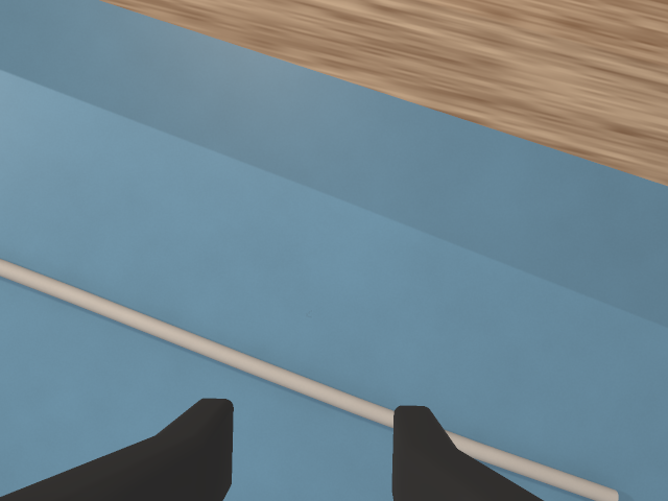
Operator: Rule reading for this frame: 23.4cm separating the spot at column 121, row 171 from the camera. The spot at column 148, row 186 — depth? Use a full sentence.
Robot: The distance from the camera to the spot at column 148, row 186 is 23.4cm.
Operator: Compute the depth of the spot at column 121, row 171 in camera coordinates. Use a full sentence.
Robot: The spot at column 121, row 171 has a depth from the camera of 23.4cm.
